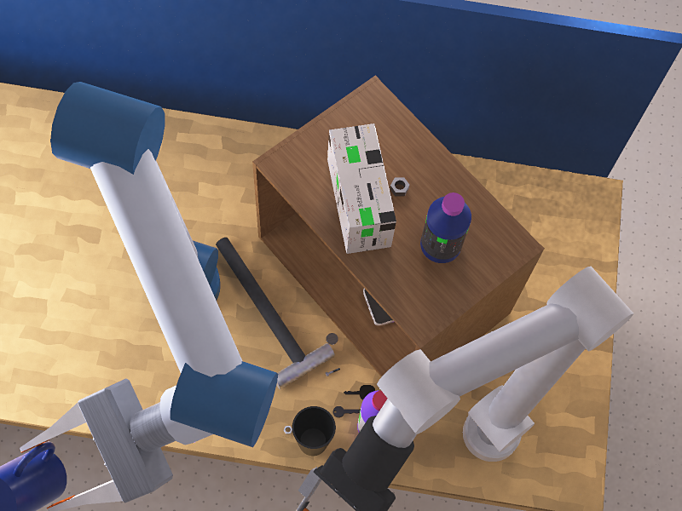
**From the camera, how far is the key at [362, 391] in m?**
1.83

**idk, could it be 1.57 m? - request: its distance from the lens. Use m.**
1.83

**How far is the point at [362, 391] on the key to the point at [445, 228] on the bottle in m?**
0.42

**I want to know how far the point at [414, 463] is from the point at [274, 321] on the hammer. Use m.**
0.34

